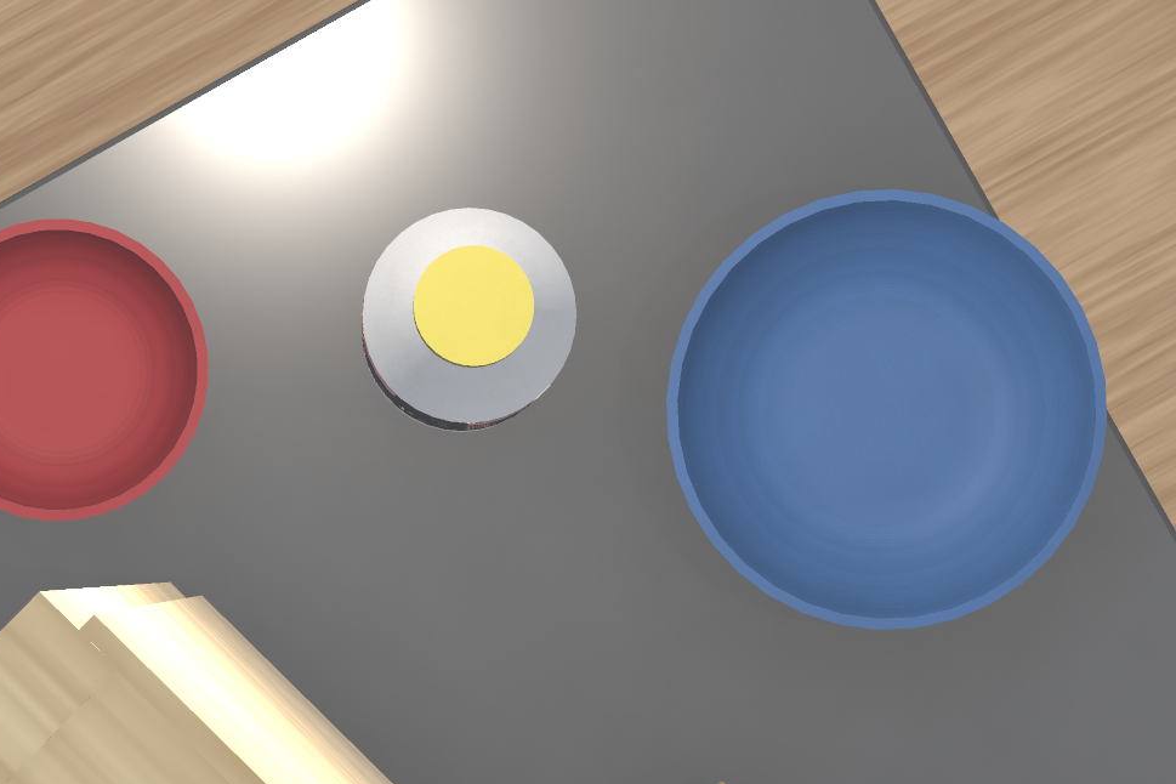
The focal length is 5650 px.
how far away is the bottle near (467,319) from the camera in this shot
Seen from the camera, the bottle near (467,319) lies at a depth of 1.4 m.
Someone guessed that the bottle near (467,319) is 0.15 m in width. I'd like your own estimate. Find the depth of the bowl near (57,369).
The depth at the bowl near (57,369) is 1.56 m.
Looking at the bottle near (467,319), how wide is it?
Edge to edge, the bottle near (467,319) spans 0.06 m.
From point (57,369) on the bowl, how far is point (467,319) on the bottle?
Measured in 3D, the distance from point (57,369) on the bowl to point (467,319) on the bottle is 0.19 m.
